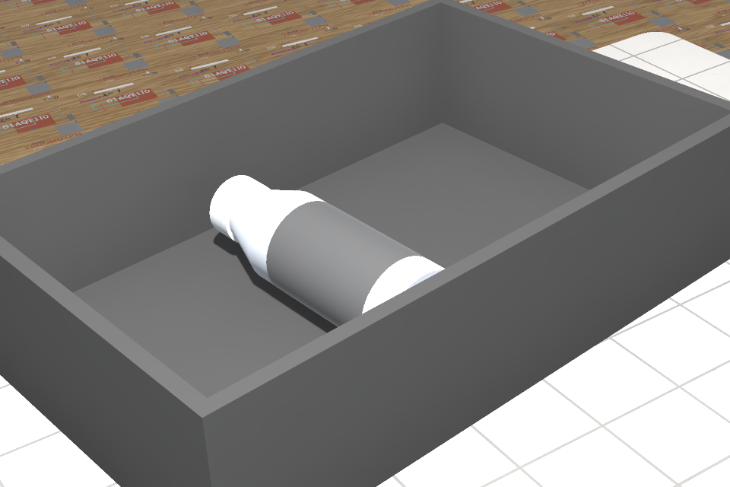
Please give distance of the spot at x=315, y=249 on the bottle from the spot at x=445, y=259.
8.6 centimeters

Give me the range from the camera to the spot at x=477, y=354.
50.7 centimeters

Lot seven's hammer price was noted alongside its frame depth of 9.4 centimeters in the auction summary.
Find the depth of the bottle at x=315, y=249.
55.9 centimeters

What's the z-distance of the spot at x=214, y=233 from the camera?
64.9 centimeters

